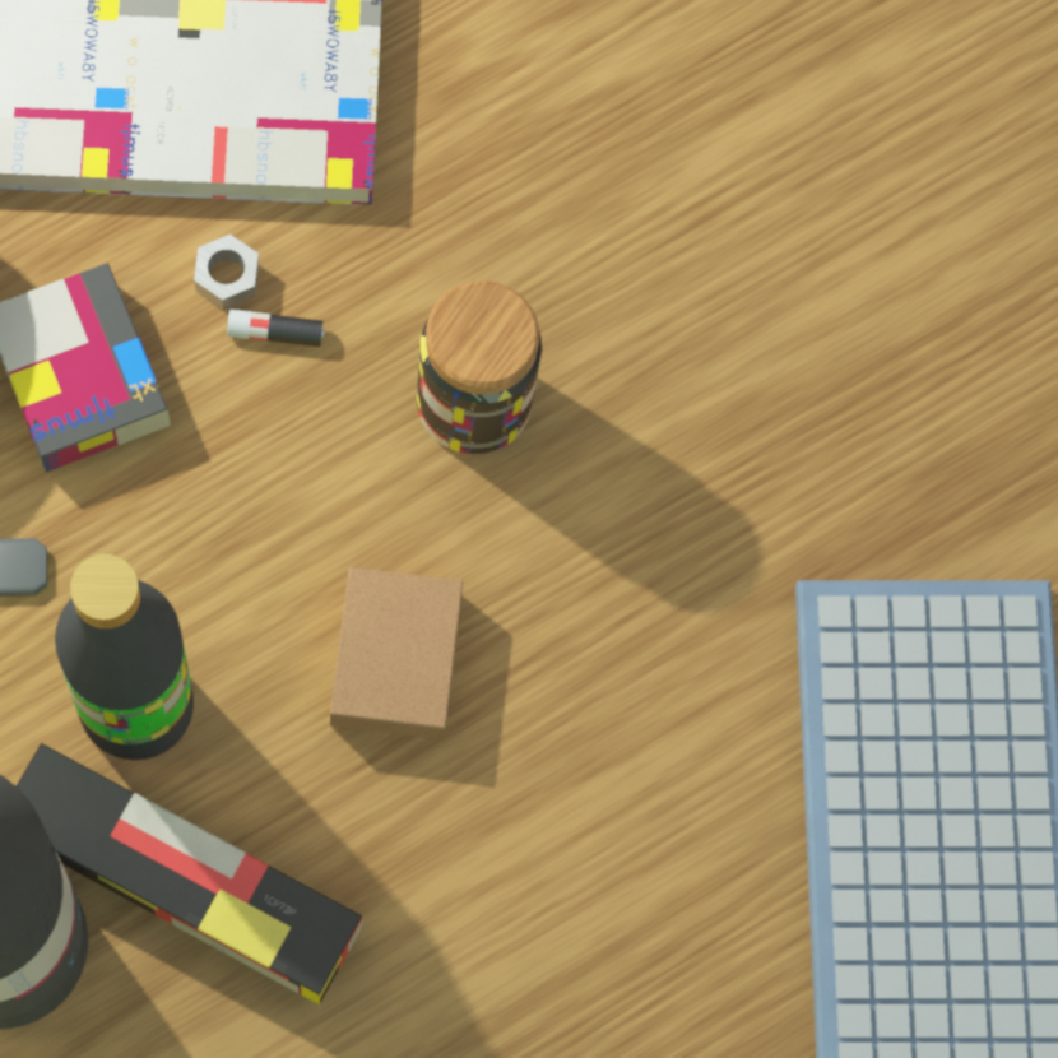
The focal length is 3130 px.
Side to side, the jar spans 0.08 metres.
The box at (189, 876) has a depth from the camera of 2.07 metres.
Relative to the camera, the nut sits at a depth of 2.24 metres.
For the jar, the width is 0.08 metres.
